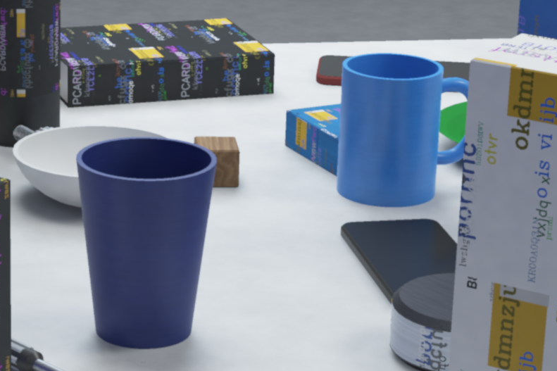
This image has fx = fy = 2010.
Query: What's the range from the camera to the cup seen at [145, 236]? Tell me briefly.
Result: Looks like 1136 millimetres.
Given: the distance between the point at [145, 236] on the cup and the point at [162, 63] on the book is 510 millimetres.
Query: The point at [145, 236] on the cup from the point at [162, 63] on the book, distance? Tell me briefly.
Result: 510 millimetres
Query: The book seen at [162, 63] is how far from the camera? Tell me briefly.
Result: Depth: 1624 millimetres.
